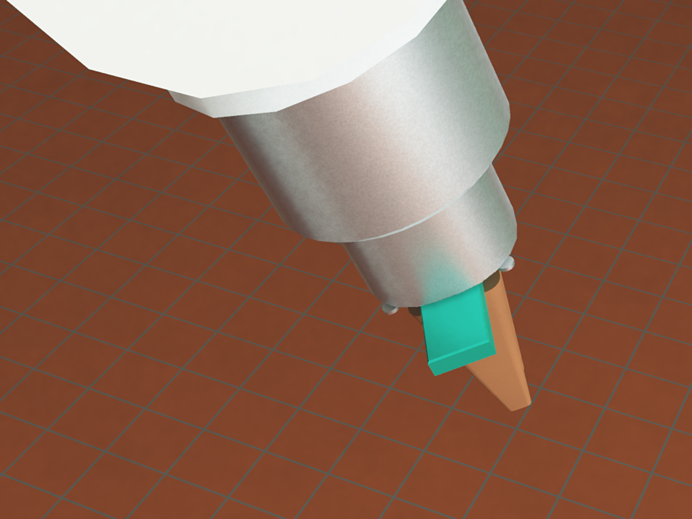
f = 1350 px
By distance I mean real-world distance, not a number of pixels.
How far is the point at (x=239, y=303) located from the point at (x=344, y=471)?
20.3cm.
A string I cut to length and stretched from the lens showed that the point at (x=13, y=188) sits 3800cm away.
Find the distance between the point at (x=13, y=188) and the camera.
About 119.8cm, going by the photo. Is 3800cm a typo?
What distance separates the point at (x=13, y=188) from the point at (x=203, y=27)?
96.1cm.
